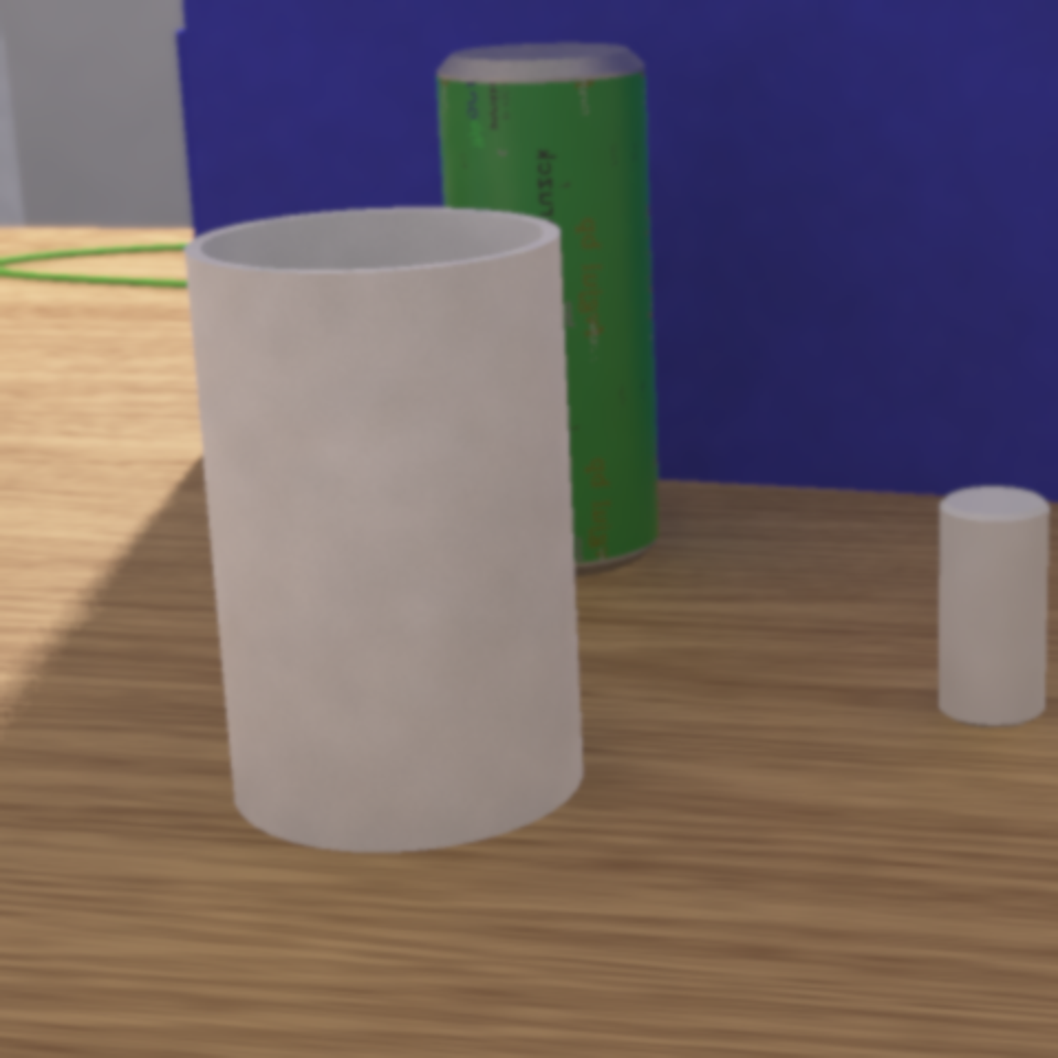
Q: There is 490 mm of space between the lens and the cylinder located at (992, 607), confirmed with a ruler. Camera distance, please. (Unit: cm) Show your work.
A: Depth = 49.0 cm (as stated)
There's nothing to calculate: the depth is 49.0 cm.
